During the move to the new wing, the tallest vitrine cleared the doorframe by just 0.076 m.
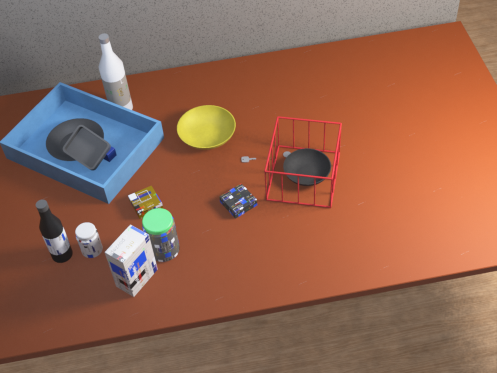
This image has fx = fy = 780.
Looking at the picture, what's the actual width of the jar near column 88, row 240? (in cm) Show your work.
Depth ≈ 215.4 cm
Opposite edges: (78, 243), (99, 236)
Size in pixels = sqrt((99 - 78)^2 + (243 - 236)^2) = 22 px
Real size = depth * size in pixels / focal length = 215.4 * 22 / 780 = 6.1 cm
